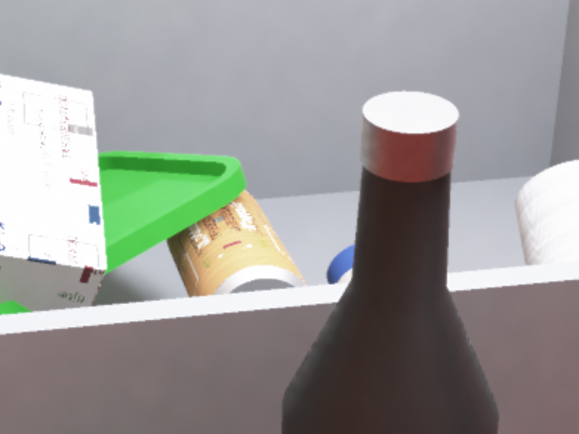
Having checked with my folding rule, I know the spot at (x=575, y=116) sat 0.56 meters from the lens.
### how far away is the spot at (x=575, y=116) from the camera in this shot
The camera is 0.56 meters from the spot at (x=575, y=116).

